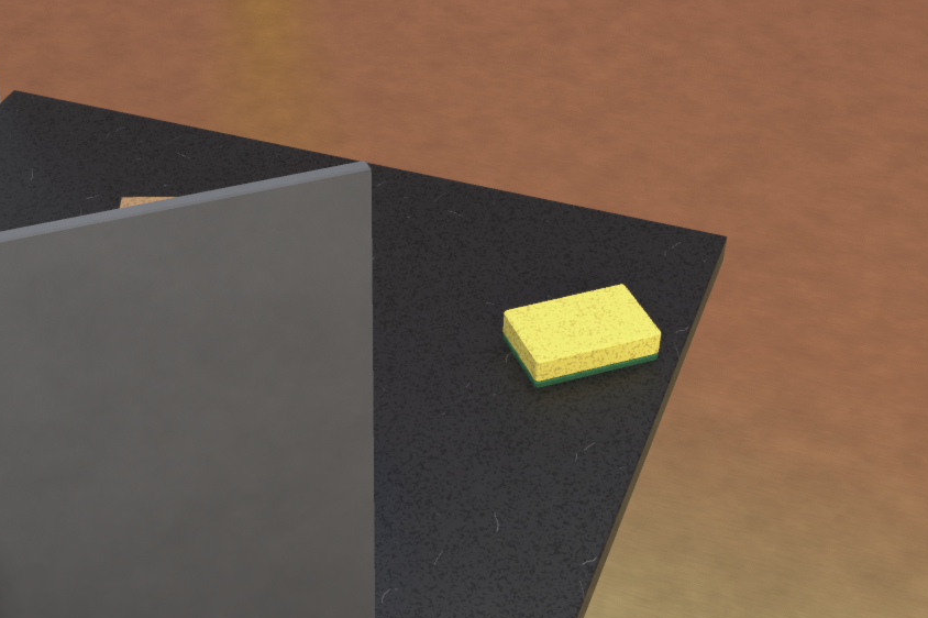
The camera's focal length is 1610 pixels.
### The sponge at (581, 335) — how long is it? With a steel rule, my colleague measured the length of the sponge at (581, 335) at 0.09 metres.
0.09 metres

